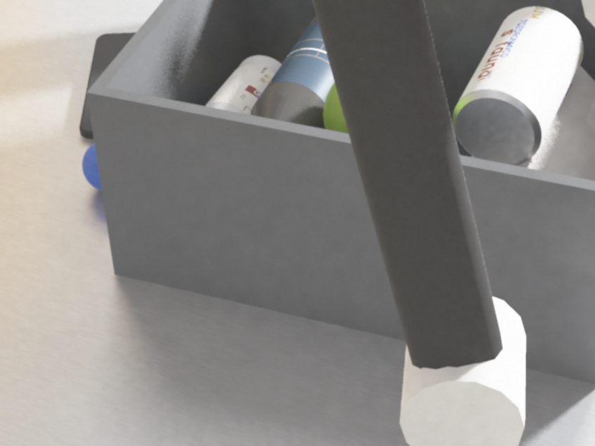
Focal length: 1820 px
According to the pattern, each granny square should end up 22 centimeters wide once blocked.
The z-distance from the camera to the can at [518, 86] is 127.7 centimeters.
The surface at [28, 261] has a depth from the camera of 141.1 centimeters.
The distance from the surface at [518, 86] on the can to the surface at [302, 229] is 18.2 centimeters.
